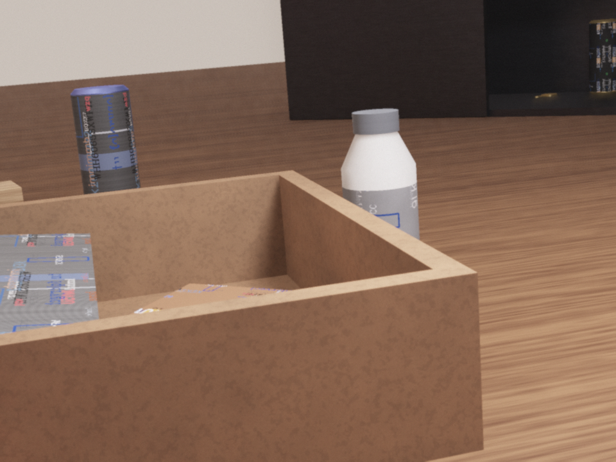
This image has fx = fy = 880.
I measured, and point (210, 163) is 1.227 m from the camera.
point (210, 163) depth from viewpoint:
1.227 m
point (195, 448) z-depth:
0.325 m
